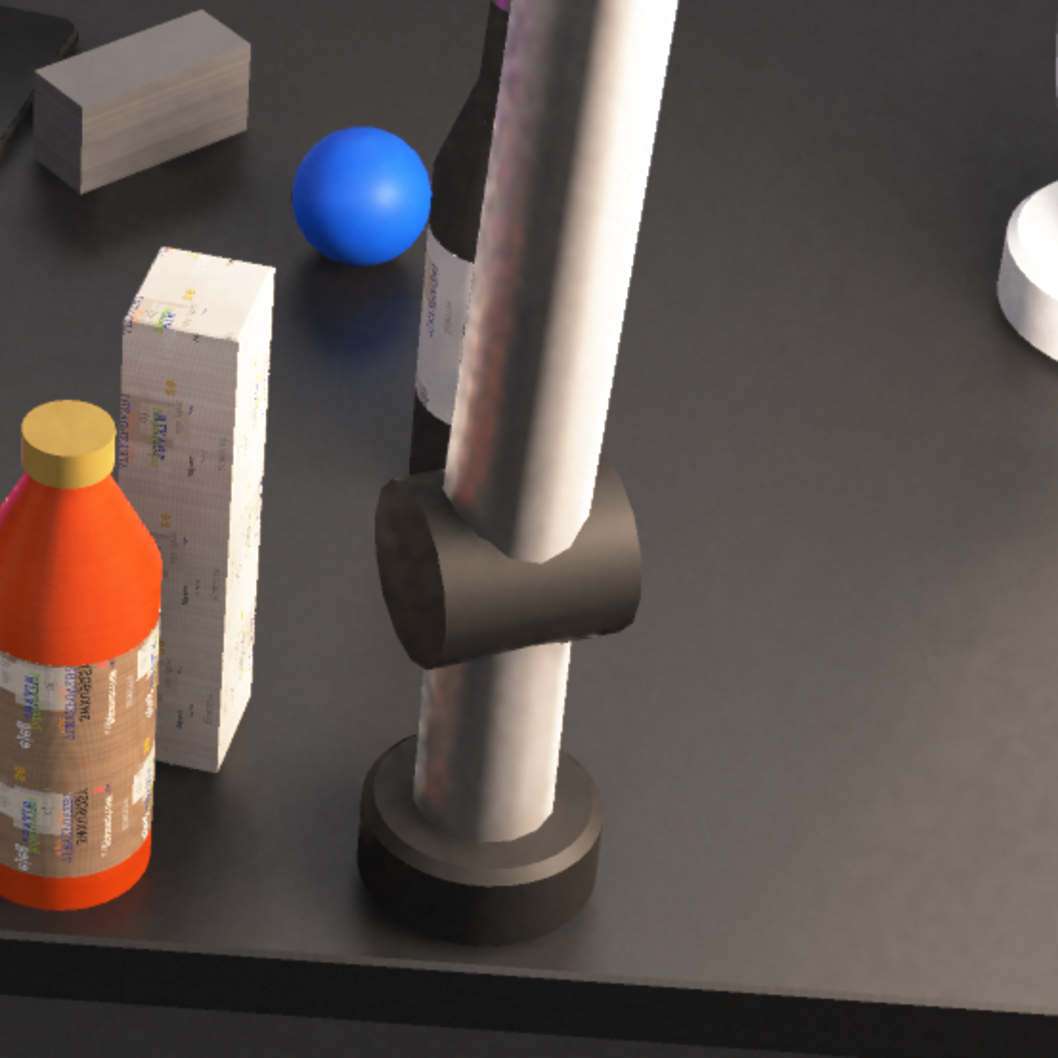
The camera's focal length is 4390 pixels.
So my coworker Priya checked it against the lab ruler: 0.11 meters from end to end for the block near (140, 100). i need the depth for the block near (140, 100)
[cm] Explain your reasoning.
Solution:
True size ~ 11.0 cm (from the question)
Edge pixels: (34, 141), (249, 61)
Size in the image = sqrt((249 - 34)**2 + (141 - 61)**2) = 229 px
Distance = focal length * true size / size in the image = 4390 * 11.0 / 229 = 210.9 cm
